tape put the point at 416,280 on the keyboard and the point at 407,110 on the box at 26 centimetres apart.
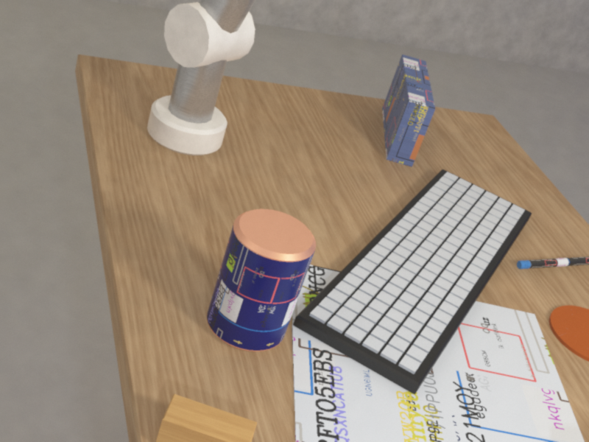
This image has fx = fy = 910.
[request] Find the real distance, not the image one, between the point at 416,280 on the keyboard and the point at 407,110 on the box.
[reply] 26 centimetres
